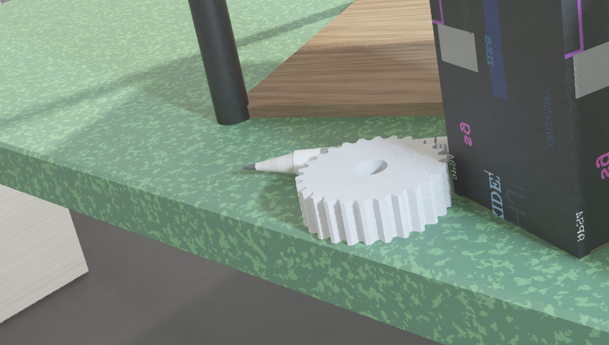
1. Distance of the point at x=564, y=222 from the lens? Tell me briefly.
Close to 11.5 inches.
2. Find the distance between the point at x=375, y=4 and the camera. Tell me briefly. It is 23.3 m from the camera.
23.3 m can't be right. It looks like about 23.3 inches.
